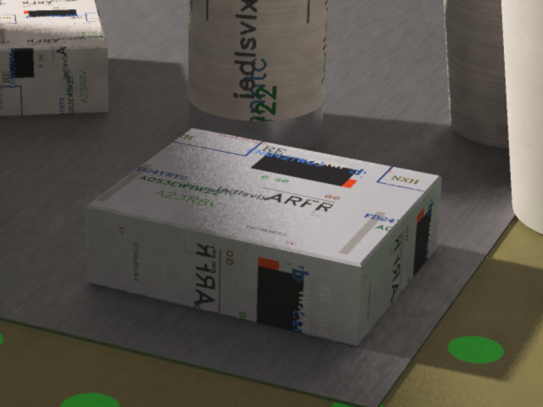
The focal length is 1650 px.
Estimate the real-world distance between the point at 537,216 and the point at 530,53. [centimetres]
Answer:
6.1 cm
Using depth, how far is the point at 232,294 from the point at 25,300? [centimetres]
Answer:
6.6 cm
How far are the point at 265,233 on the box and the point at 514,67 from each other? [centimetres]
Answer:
11.4 cm
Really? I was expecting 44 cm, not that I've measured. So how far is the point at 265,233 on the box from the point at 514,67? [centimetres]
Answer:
11.4 cm
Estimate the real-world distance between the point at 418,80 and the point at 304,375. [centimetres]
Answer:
26 cm
